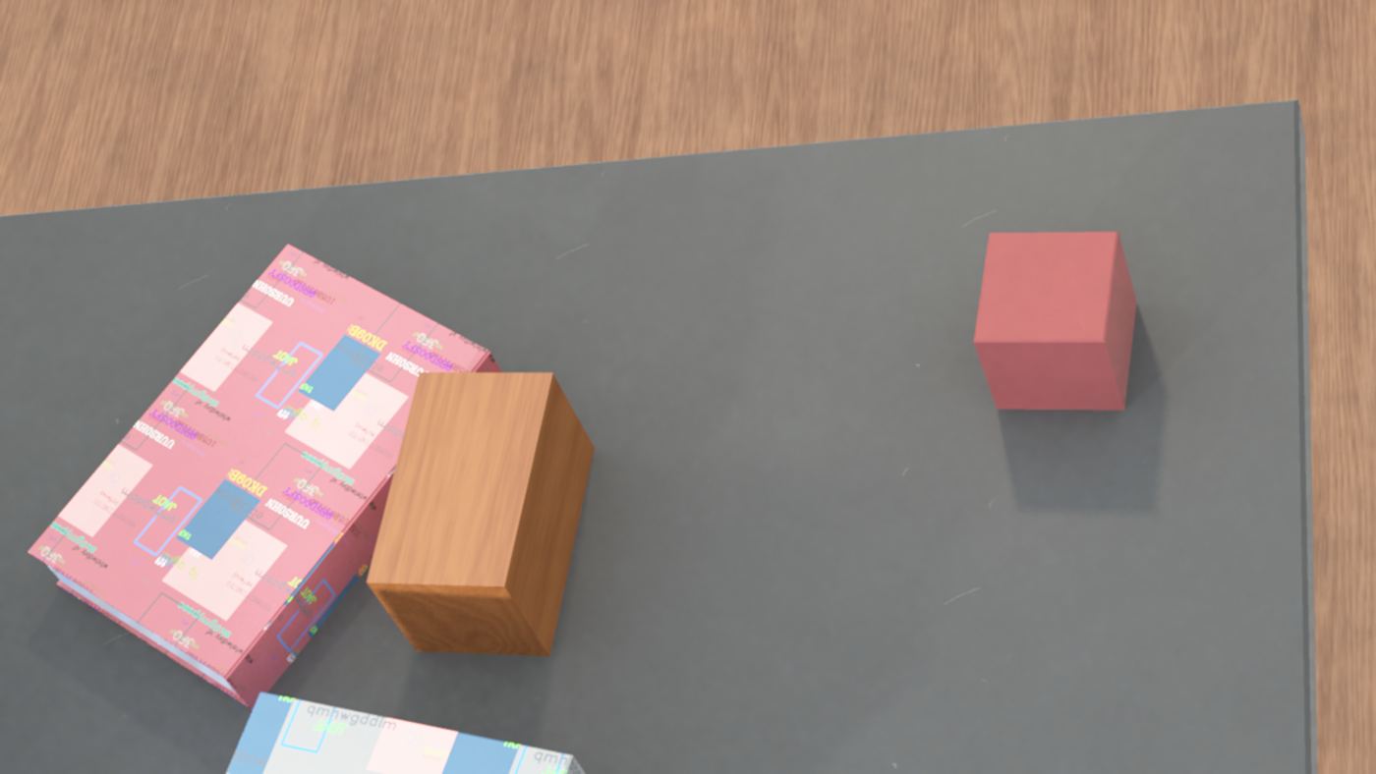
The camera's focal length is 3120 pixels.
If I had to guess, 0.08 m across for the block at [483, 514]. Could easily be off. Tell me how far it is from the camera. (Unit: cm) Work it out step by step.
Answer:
True size ~ 8.0 cm
Edges: (390, 491), (576, 532)
Apparent size = sqrt((576 - 390)**2 + (532 - 491)**2) = 190 px
Depth = focal length * true size / apparent size = 3120 * 8.0 / 190 = 131.4 cm
